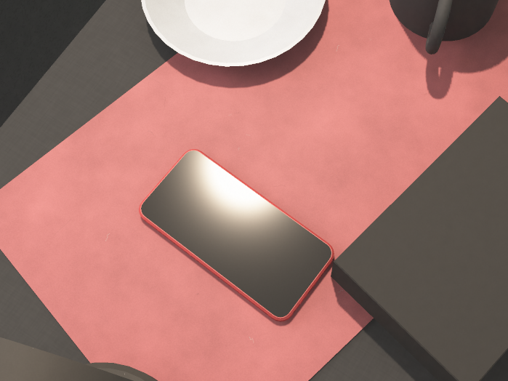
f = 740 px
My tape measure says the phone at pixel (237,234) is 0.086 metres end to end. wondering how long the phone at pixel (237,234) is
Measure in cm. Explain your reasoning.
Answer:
Real size ≈ 8.6 cm (given)
Answer: 8.6 cm
